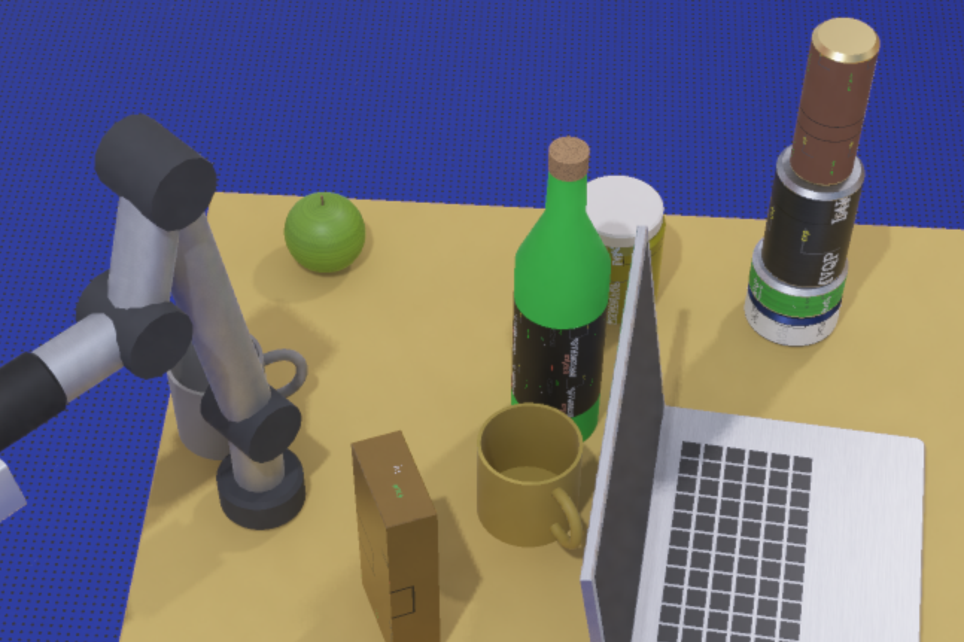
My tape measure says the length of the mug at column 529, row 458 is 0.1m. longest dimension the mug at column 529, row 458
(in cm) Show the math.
Real size ≈ 10.0 cm, as given
There's nothing to calculate: the length is 10.0 cm.
